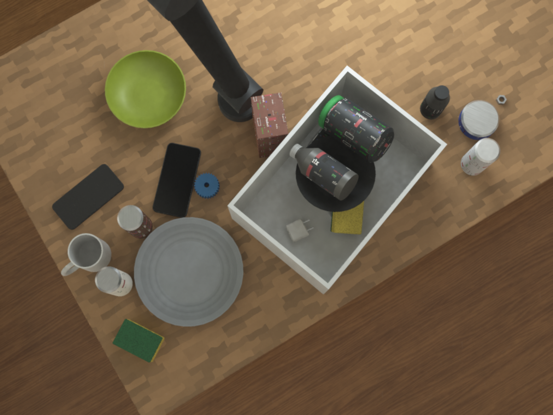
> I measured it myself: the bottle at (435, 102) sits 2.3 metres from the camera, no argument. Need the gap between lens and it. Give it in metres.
2.3
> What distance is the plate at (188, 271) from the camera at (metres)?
2.3
